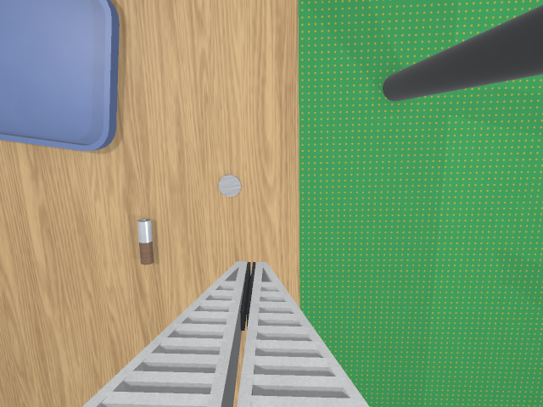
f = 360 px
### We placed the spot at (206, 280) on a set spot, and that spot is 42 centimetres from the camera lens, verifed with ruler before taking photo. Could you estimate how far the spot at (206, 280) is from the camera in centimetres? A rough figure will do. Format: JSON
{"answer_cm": 42}

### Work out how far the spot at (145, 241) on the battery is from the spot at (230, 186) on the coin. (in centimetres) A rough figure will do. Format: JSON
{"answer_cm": 11}

